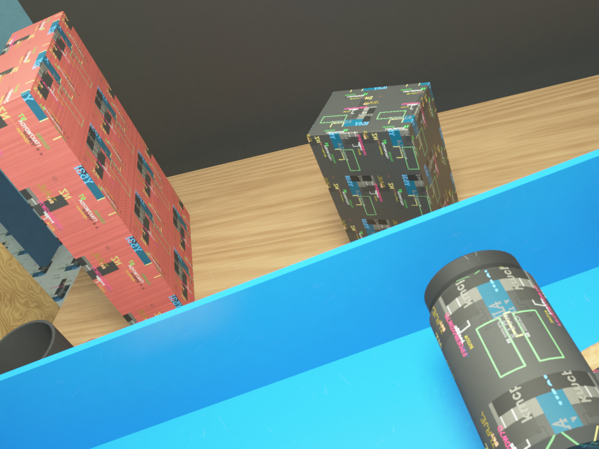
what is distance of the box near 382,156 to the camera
506 mm.
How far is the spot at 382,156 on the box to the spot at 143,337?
244 mm.
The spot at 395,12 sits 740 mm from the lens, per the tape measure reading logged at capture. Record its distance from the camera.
740 mm.
